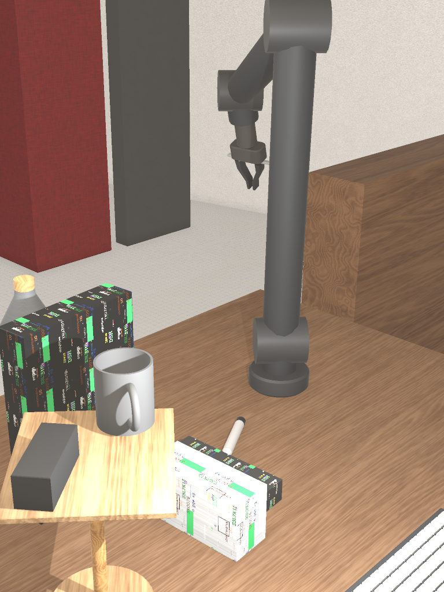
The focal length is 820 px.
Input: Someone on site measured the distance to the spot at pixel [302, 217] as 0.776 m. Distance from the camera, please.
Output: 0.776 m
